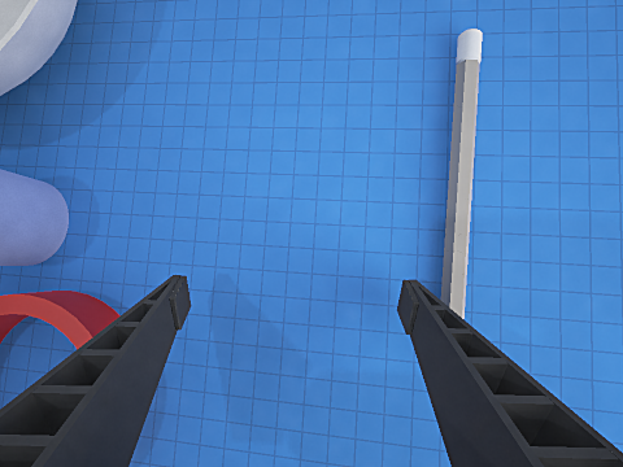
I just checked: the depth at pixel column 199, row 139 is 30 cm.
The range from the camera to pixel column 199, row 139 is 30 cm.
